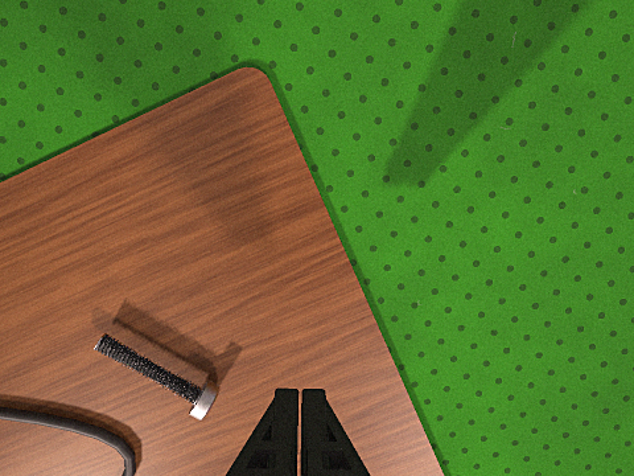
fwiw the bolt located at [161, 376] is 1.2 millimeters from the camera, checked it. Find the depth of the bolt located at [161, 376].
It looks closer to 187 millimeters, so I'd double-check that 1.2 millimeters.
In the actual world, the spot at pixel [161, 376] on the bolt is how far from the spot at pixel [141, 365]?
About 9 millimeters
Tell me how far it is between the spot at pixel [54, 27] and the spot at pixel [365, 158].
About 123 millimeters
